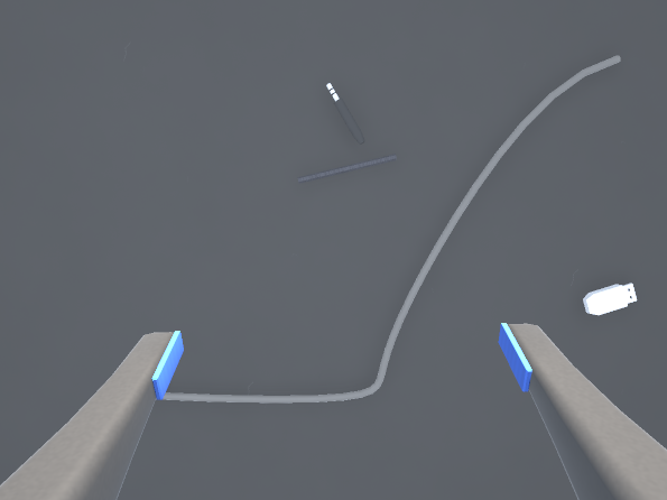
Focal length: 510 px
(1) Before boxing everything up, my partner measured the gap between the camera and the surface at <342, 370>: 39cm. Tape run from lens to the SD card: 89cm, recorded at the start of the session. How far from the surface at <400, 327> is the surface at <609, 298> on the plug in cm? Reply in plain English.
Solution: Between the surface at <609, 298> on the plug and the surface at <400, 327>, the distance is 16cm.
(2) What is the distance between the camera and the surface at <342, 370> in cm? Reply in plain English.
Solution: Relative to the camera, the surface at <342, 370> sits at a depth of 39cm.
